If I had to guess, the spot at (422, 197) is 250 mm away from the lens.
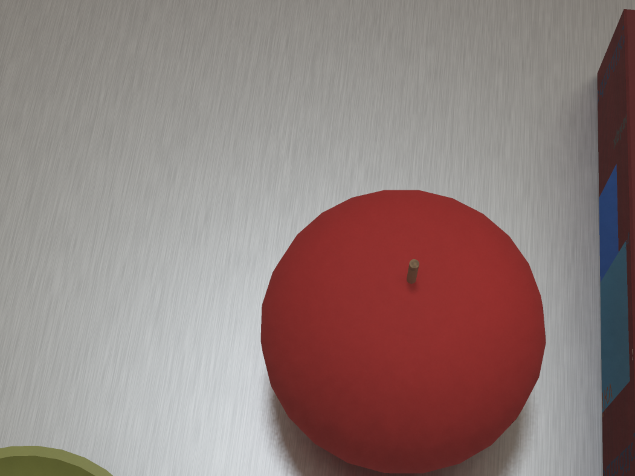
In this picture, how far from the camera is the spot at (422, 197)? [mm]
299 mm
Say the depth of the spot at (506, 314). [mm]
280 mm
